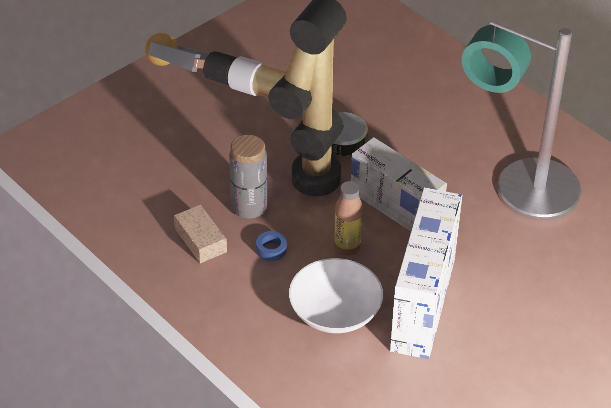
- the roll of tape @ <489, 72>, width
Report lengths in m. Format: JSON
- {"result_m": 0.1}
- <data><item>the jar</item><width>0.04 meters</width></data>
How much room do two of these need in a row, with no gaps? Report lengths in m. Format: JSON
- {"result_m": 0.08}
